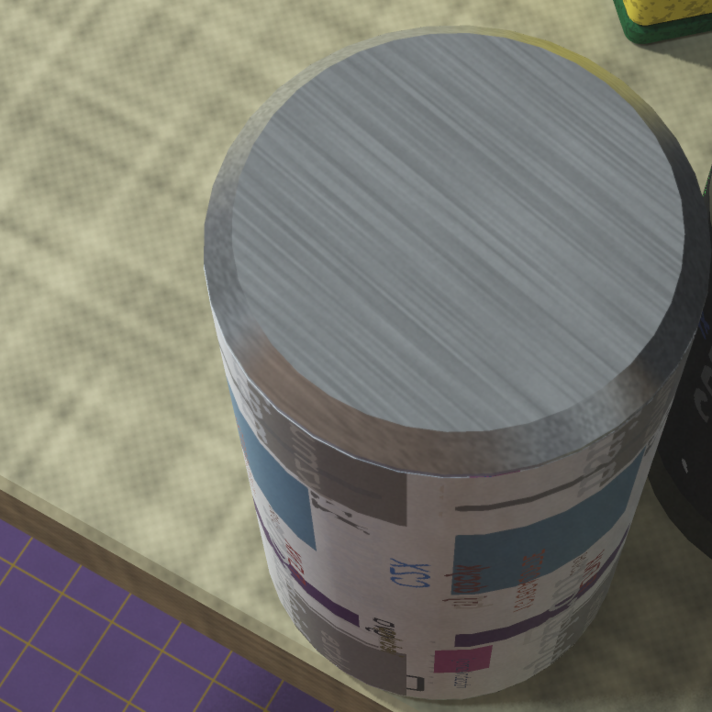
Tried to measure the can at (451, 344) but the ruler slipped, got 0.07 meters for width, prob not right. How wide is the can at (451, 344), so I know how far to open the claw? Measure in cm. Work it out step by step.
Depth ≈ 24.2 cm
Edge pixels: (206, 277), (662, 432)
Size in pixels = √((662 − 206)² + (432 − 277)²) = 482 px
Focal length ≈ 1830 px
Physical size = depth × size in pixels ÷ focal length = 24.2 × 482 ÷ 1830 = 6.4 cm
